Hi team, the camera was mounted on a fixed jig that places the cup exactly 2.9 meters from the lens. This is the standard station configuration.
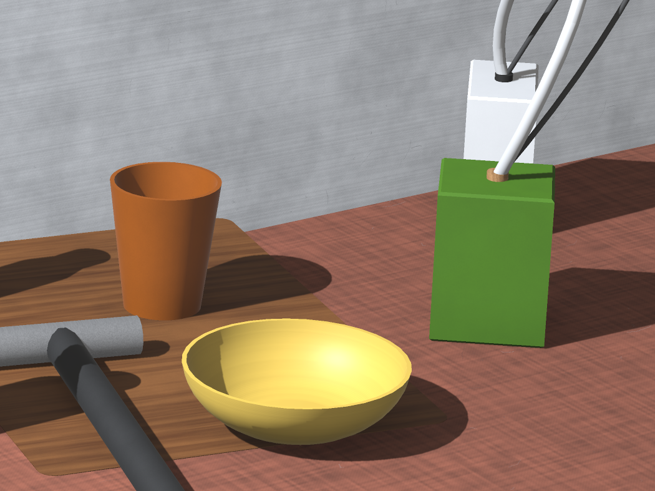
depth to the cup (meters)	2.9
